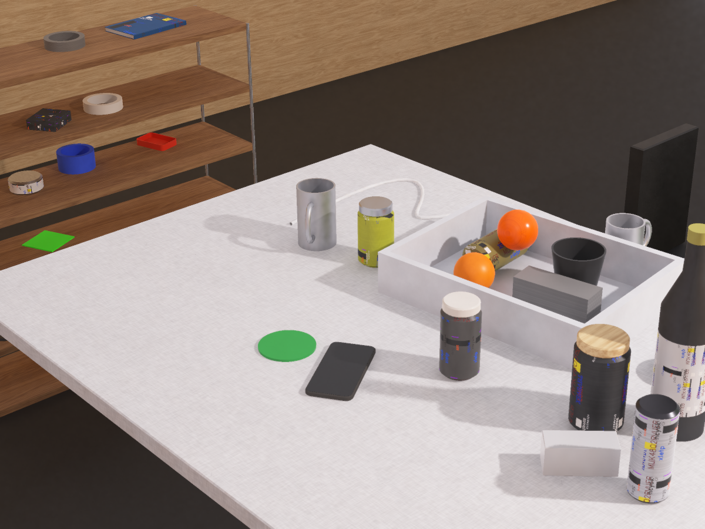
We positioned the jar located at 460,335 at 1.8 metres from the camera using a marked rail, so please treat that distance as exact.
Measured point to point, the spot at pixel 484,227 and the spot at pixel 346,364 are 0.52 metres apart.
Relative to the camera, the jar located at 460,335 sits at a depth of 1.8 metres.
